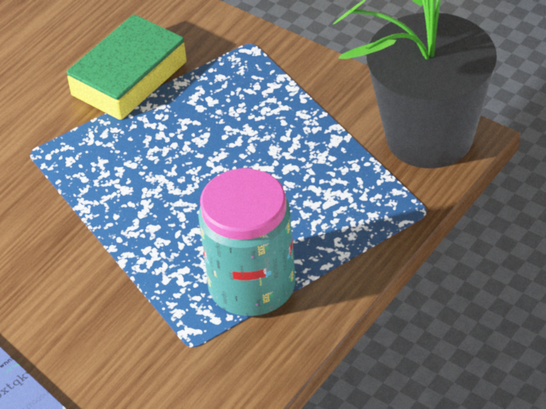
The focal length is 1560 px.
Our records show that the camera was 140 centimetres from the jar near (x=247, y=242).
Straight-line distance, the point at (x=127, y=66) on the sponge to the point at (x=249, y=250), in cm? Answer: Straight line: 36 cm.
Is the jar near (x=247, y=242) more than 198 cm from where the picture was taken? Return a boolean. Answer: False
